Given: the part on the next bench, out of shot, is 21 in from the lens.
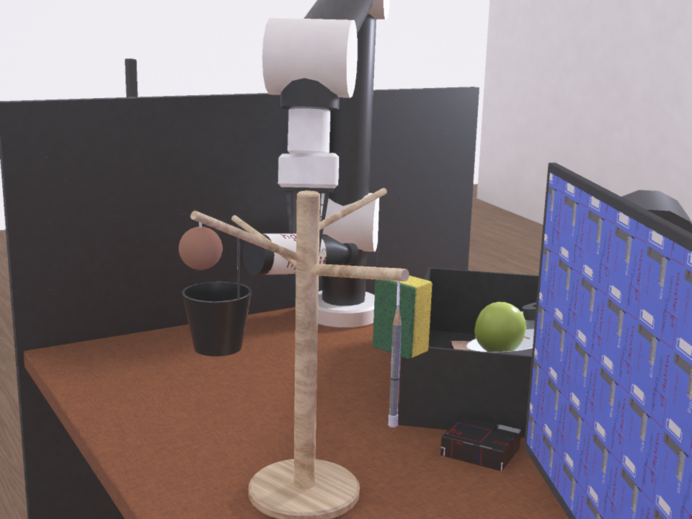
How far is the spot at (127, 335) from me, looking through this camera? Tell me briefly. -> Around 64 in.
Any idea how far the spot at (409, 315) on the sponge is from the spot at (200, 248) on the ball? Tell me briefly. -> Just about 12.6 in.
